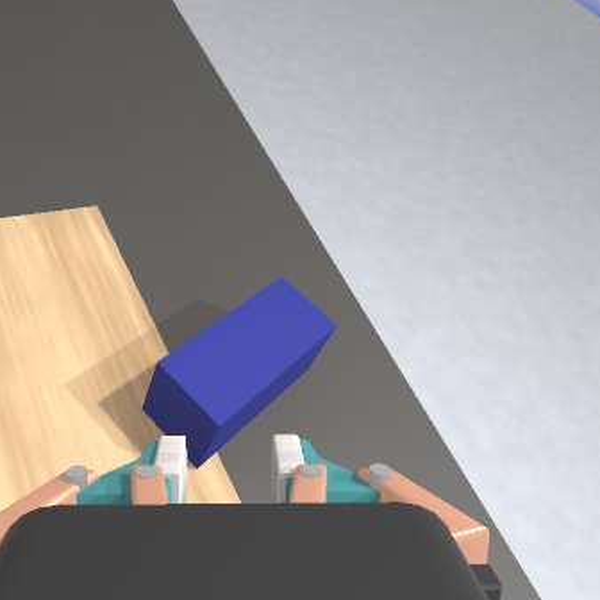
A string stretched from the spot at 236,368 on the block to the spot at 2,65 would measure 28 centimetres.
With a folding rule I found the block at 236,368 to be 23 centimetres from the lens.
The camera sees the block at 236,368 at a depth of 23 centimetres.
